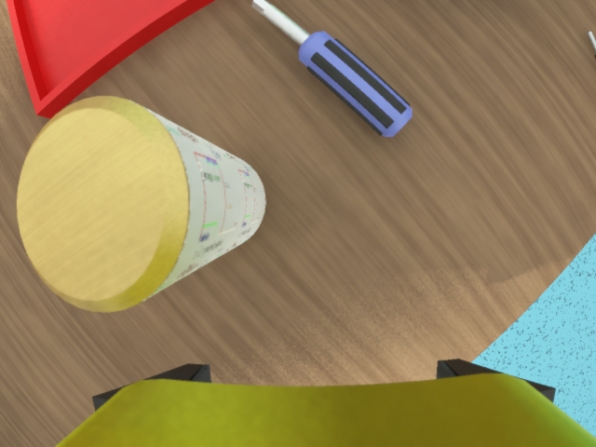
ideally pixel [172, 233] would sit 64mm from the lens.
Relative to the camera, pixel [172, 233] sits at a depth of 78mm.
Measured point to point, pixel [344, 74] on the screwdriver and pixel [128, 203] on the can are 141mm apart.
